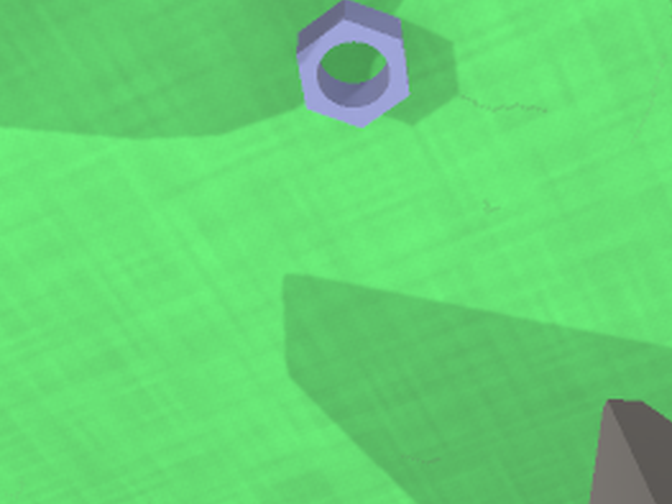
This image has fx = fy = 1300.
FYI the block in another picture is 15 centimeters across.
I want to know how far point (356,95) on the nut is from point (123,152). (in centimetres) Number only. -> 3.2
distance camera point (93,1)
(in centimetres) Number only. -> 15.9
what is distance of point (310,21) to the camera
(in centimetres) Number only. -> 16
